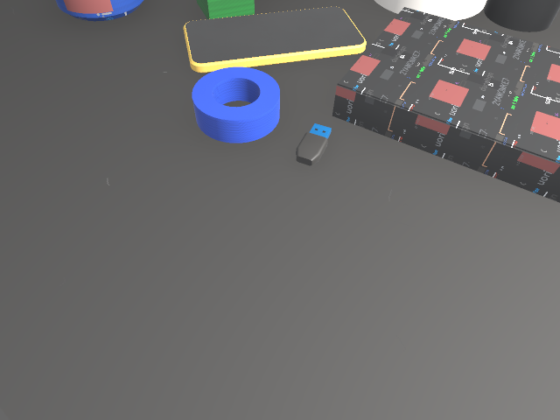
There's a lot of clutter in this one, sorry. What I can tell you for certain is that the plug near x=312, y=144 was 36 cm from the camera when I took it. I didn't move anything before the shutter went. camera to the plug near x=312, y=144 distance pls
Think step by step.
Depth = 36.0 cm (from the question)
Answer: 36.0 cm
